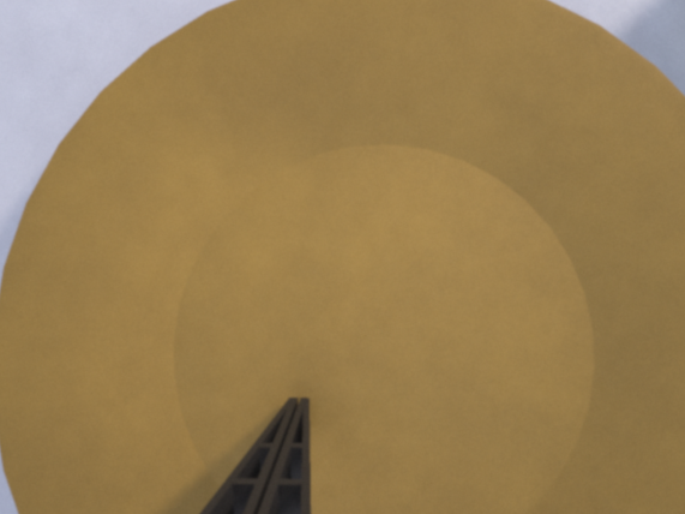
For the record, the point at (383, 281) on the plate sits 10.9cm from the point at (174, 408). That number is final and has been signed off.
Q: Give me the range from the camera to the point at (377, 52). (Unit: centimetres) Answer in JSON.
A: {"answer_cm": 19.1}
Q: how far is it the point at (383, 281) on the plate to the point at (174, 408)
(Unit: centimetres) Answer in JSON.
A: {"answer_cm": 10.9}
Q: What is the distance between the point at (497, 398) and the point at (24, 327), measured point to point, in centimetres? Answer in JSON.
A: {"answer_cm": 20.3}
